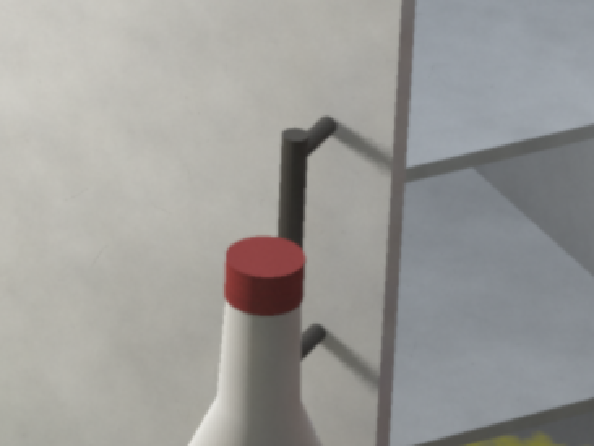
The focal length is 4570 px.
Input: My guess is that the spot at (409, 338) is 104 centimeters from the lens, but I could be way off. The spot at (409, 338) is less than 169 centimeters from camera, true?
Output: nope
